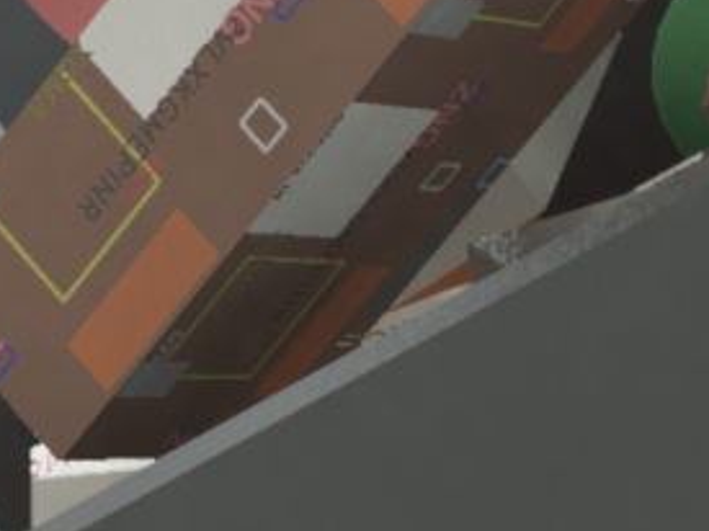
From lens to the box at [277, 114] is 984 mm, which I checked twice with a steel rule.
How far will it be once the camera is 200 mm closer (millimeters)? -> 784 mm
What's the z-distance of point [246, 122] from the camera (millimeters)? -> 988 mm
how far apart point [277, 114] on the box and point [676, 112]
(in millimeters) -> 267 mm
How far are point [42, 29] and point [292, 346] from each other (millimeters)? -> 300 mm
